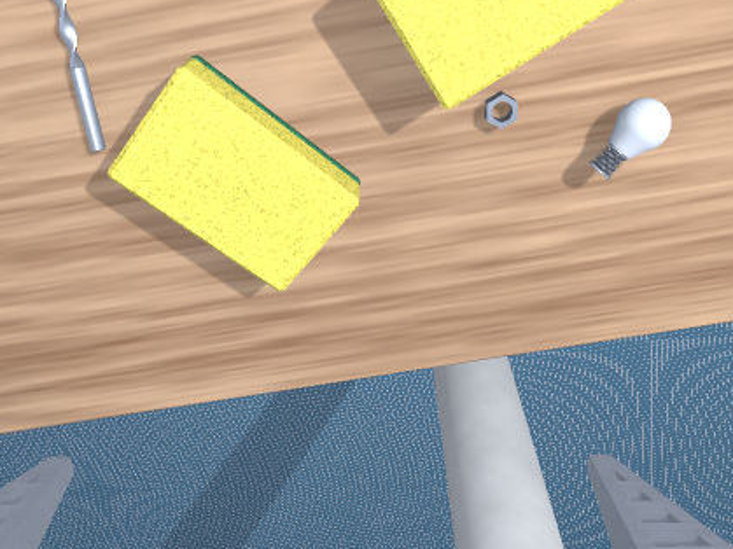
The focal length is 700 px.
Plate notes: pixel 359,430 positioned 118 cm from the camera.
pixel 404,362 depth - 29 cm
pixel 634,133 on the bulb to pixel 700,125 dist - 3 cm
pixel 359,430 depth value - 118 cm
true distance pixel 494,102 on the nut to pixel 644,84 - 5 cm
